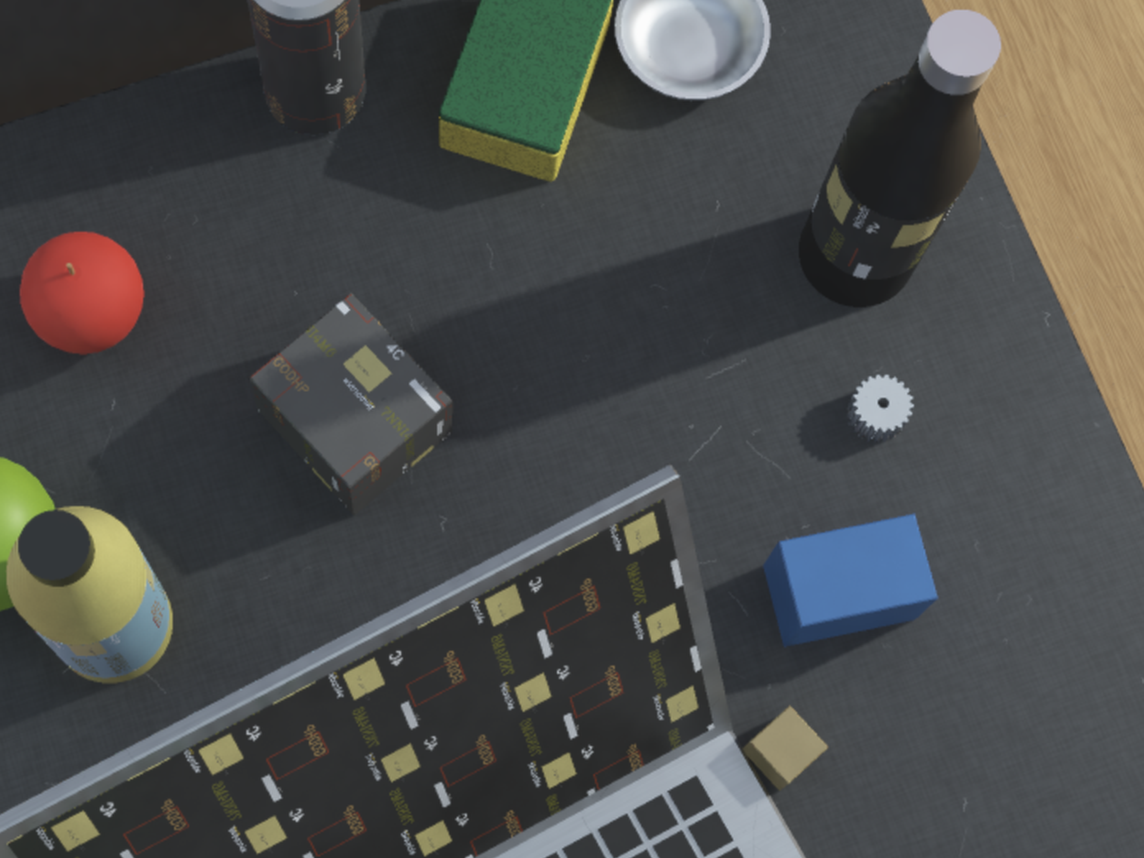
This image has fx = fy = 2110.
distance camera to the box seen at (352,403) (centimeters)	100.7
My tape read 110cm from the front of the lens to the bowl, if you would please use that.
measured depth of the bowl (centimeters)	110
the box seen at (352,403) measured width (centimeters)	8.2
